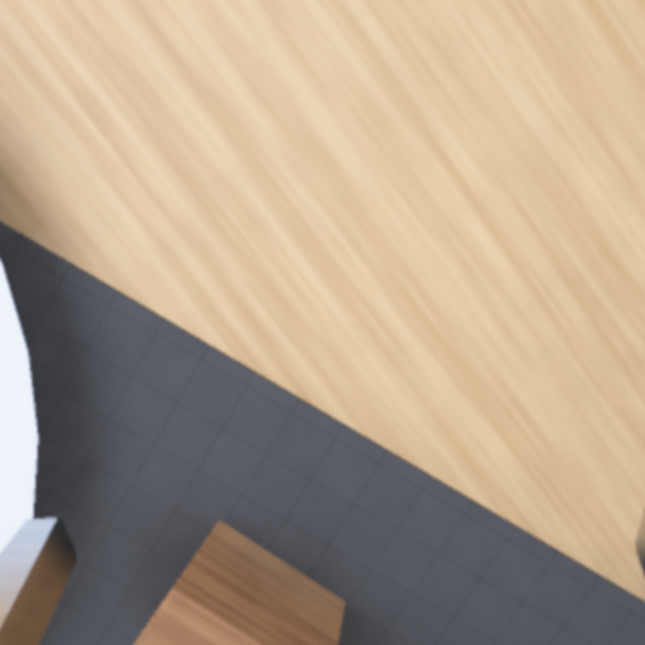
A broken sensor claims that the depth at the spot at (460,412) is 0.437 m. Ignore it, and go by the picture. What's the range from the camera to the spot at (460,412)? 0.149 m
